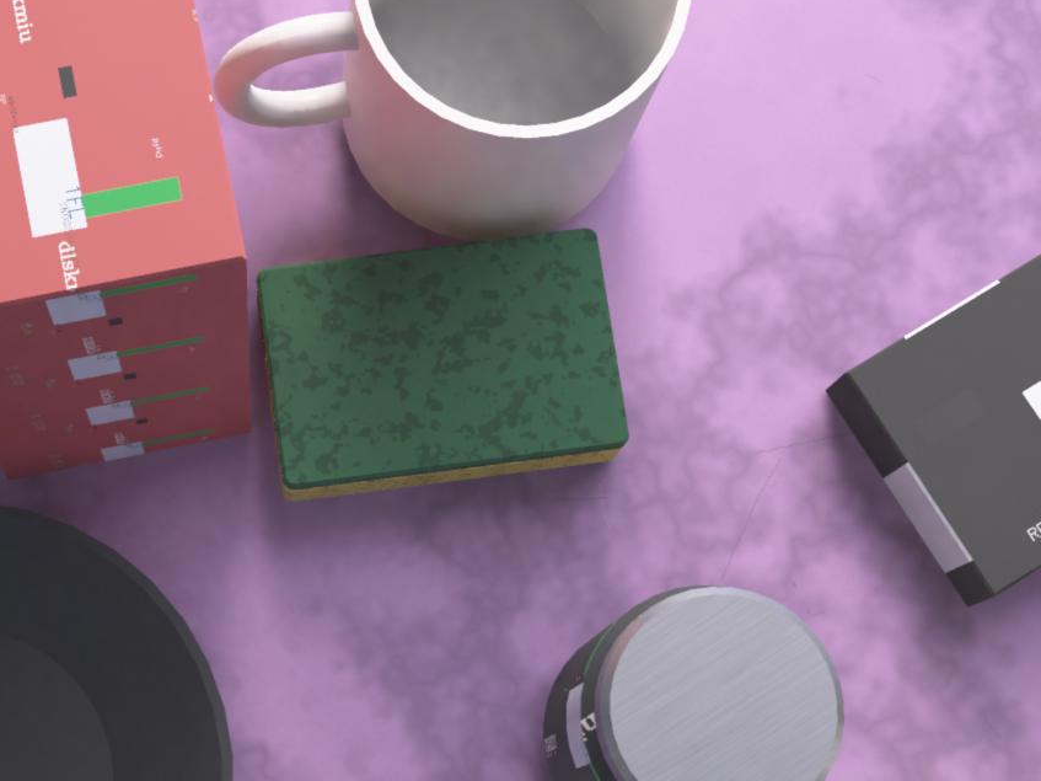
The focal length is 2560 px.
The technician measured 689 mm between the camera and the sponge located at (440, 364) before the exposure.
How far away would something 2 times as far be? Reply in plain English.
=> Going by the figure you gave, it's 1378 mm.
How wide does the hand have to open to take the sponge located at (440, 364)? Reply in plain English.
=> Edge to edge, the sponge located at (440, 364) spans 64 mm.
